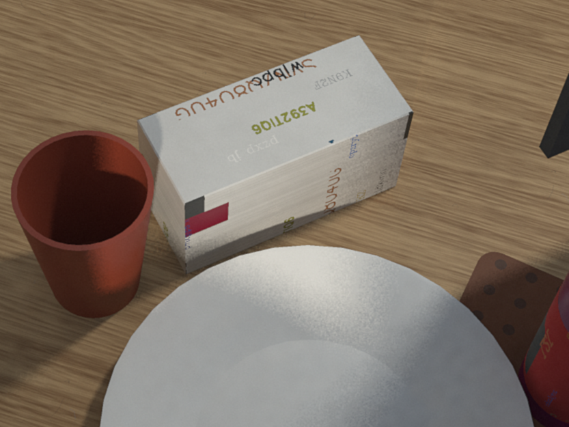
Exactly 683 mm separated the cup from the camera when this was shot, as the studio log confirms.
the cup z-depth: 683 mm.
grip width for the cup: 67 mm.
